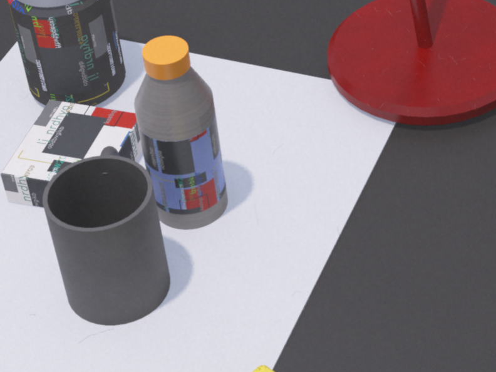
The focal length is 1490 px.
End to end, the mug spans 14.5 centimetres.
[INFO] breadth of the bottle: 6.7 centimetres
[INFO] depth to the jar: 140.9 centimetres
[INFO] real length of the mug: 14.5 centimetres
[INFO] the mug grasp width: 8.8 centimetres
